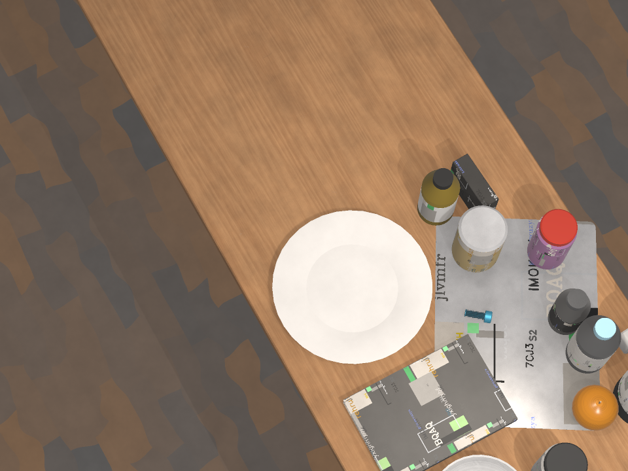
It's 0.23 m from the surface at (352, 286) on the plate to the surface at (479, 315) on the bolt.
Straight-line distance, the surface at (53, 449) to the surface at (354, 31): 1.25 m.
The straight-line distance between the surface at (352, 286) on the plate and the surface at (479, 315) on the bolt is 0.23 m.
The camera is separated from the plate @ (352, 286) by 2.53 m.
